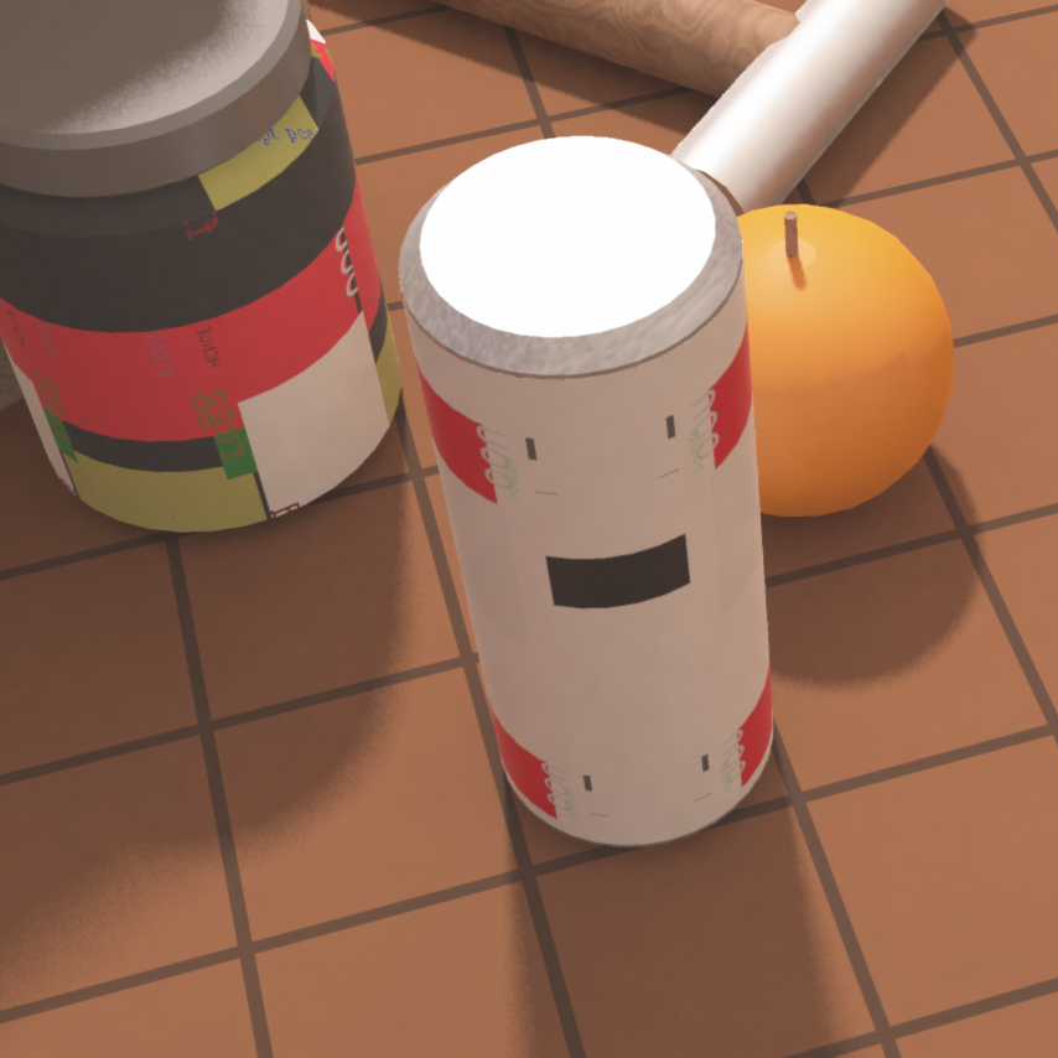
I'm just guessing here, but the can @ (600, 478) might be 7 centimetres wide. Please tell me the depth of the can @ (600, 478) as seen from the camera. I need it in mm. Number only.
370

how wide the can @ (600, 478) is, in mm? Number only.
51

